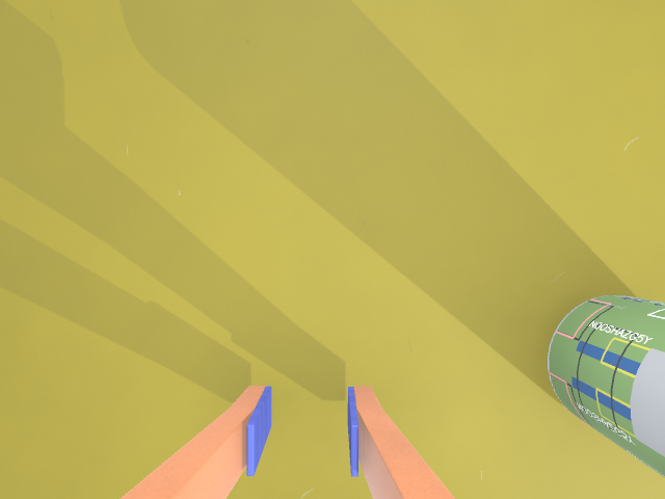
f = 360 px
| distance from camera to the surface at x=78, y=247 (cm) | 14.5 |
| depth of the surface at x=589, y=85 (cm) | 14.6 |
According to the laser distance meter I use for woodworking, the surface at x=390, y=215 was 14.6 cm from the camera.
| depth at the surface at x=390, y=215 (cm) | 14.6 |
